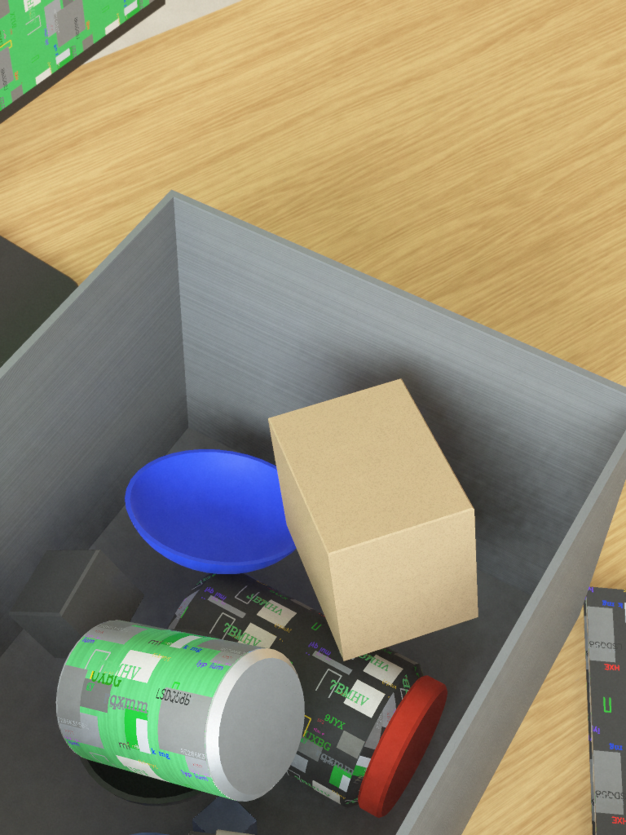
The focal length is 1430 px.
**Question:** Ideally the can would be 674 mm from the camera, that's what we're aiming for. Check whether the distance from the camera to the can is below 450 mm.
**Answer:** no

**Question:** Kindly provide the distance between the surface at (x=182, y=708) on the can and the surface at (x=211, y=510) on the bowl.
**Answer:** Estimated: 211 mm.

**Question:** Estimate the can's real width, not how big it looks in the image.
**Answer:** My estimate is 72 mm.

